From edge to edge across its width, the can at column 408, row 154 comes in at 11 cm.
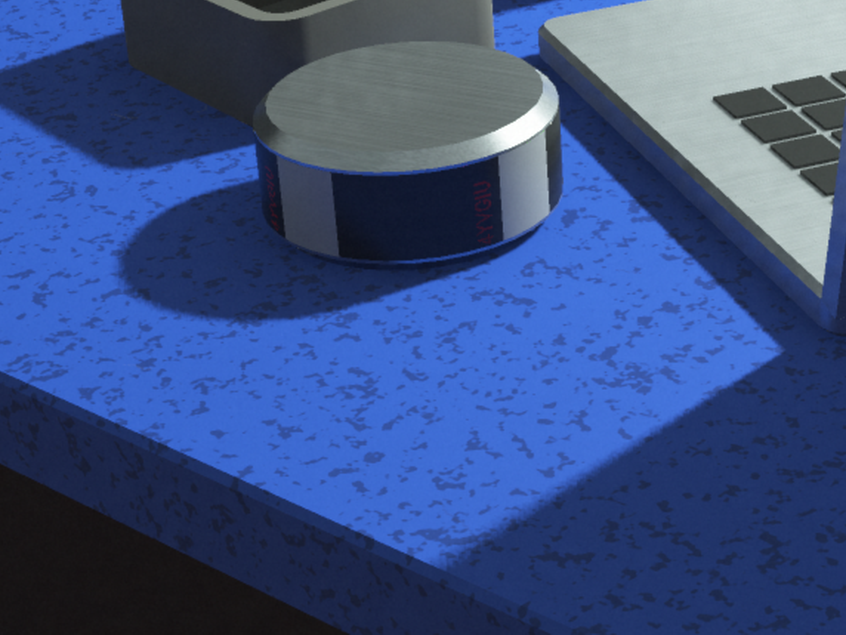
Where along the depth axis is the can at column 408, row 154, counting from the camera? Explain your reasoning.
Actual size = 11.0 cm, as given
Opposite edges: (258, 168), (561, 143)
Size in pixels = √((561 - 258)² + (168 - 143)²) = 304 px
Focal length ≈ 2350 px
Distance from the camera = focal length × actual size / size in pixels = 2350 × 11.0 / 304 = 85.0 cm
